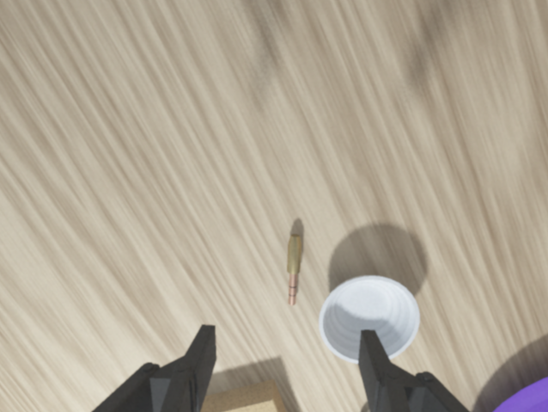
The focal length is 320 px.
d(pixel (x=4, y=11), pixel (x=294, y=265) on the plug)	272mm.
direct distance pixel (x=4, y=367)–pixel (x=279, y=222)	286mm.
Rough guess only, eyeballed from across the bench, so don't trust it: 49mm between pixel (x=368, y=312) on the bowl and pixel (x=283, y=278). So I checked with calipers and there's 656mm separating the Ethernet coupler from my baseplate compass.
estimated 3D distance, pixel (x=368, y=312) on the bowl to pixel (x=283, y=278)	78mm.
